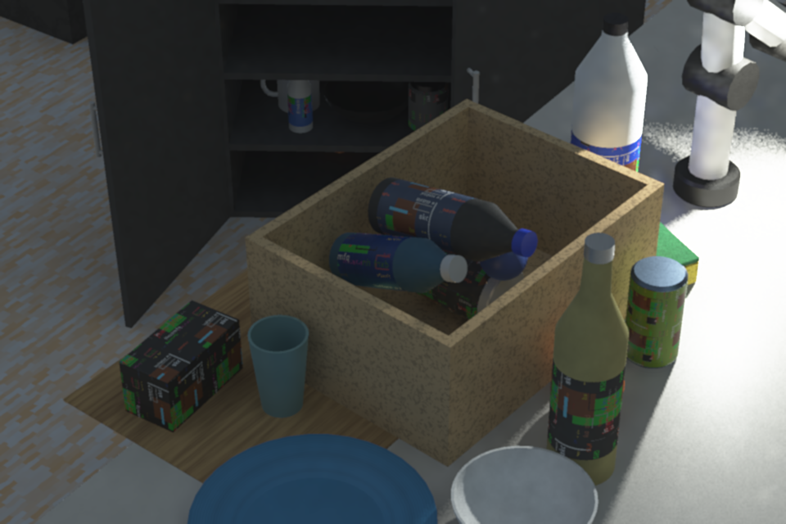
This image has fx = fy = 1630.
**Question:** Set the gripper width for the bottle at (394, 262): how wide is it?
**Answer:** About 0.06 metres

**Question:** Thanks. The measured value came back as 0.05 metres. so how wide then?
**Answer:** 0.05 metres

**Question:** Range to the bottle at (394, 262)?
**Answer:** About 1.5 metres

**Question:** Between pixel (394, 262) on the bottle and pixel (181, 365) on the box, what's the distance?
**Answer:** About 0.22 metres

